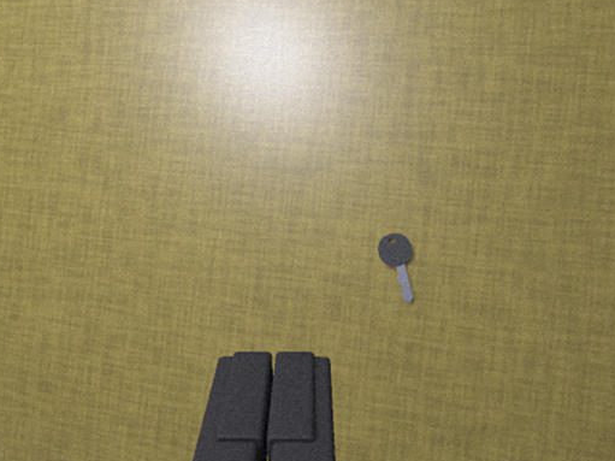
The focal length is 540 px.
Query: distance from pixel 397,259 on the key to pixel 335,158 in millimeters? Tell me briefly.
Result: Measured point to point, pixel 397,259 on the key and pixel 335,158 are 76 mm apart.
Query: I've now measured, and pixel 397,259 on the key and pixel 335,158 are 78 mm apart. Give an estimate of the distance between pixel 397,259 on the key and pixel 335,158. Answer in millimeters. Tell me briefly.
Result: From pixel 397,259 on the key to pixel 335,158 it is 78 mm.
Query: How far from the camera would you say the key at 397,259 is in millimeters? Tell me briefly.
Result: Seen from the camera, the key at 397,259 lies at a depth of 343 mm.
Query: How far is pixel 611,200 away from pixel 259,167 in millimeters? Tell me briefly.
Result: The straight-line distance between pixel 611,200 and pixel 259,167 is 218 mm.
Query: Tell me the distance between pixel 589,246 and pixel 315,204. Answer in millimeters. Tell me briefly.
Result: The Euclidean distance from pixel 589,246 to pixel 315,204 measures 166 mm.
